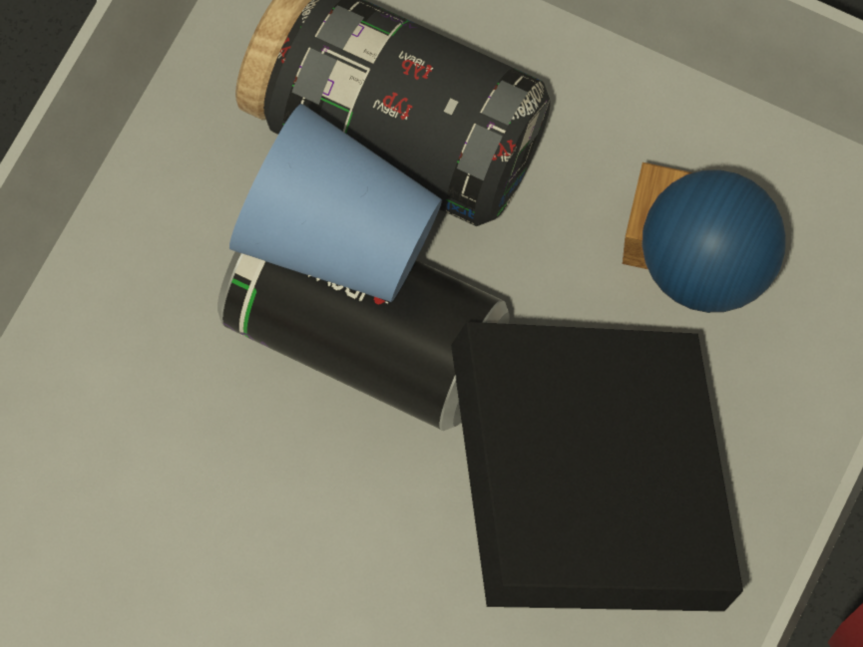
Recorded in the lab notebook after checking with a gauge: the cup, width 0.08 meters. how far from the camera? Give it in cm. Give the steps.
Physical size ≈ 8.0 cm, as given
Endpoints: (258, 172), (418, 252)
Apparent size = √((418 − 258)² + (252 − 172)²) = 179 px
Focal length ≈ 3330 px
Depth = focal length × physical size / apparent size = 3330 × 8.0 / 179 = 148.8 cm
